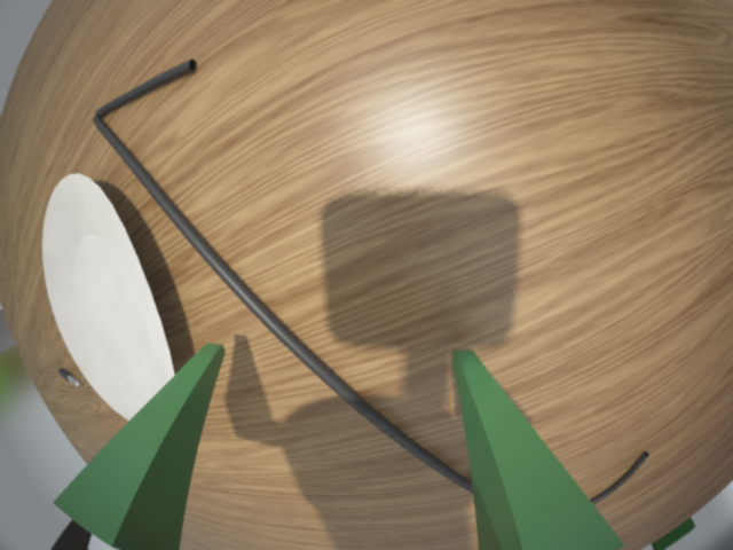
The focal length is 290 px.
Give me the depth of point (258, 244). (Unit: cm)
9.6 centimeters.
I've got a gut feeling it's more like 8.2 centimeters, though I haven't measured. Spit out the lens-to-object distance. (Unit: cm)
9.6 centimeters.
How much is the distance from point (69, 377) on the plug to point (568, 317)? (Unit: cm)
39.1 centimeters.
